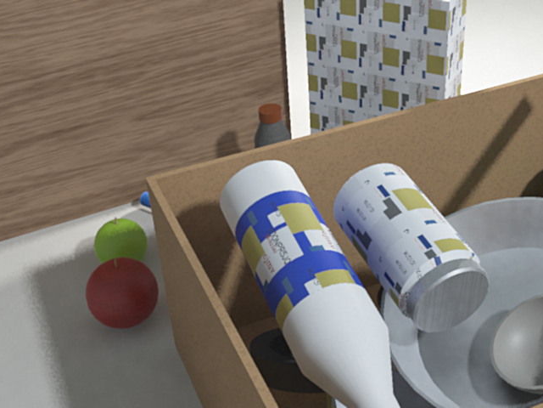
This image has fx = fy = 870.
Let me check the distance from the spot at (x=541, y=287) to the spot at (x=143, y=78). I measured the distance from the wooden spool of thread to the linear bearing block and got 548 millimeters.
The 3D distance between the spot at (x=541, y=287) and the spot at (x=143, y=78) comes to 570 millimeters.
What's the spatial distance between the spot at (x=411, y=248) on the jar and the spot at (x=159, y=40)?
In the real scene, the spot at (x=411, y=248) on the jar and the spot at (x=159, y=40) are separated by 522 millimeters, point to point.
